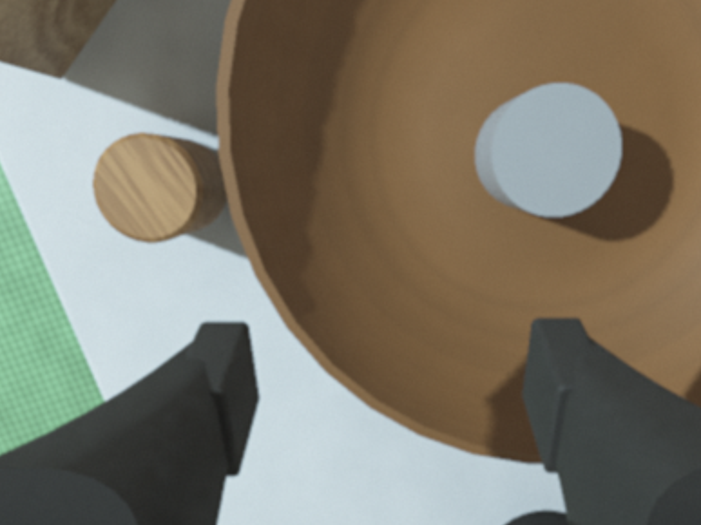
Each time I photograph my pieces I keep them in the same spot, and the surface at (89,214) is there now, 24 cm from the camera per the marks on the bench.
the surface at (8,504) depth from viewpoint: 7.4 cm
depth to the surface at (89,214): 24 cm
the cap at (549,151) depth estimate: 19.2 cm
